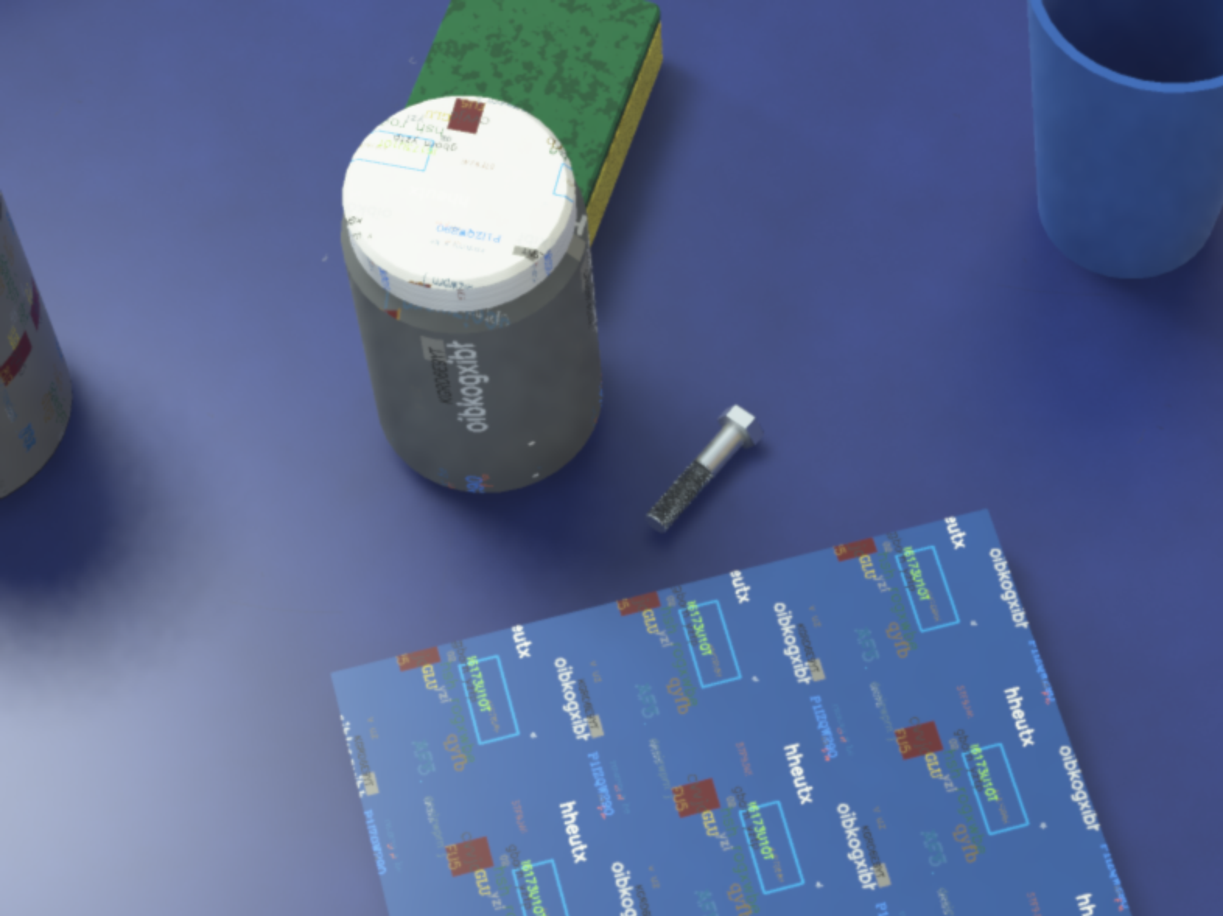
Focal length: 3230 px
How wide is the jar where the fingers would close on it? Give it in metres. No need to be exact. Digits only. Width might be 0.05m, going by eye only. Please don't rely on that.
0.07
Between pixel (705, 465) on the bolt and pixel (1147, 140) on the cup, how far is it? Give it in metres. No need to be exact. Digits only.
0.16
